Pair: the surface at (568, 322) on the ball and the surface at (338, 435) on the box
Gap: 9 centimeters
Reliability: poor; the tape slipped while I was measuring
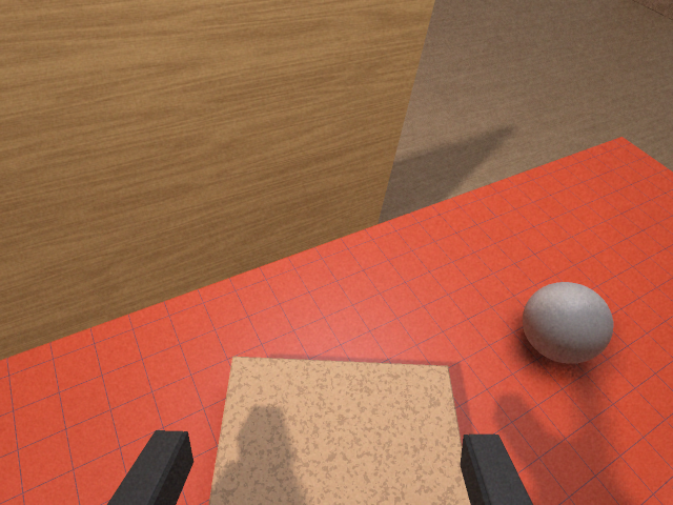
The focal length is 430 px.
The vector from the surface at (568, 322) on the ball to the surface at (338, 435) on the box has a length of 12 centimeters.
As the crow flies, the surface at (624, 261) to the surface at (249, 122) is 43 centimeters.
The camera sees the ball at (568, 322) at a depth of 21 centimeters.
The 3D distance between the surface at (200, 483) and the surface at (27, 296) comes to 52 centimeters.
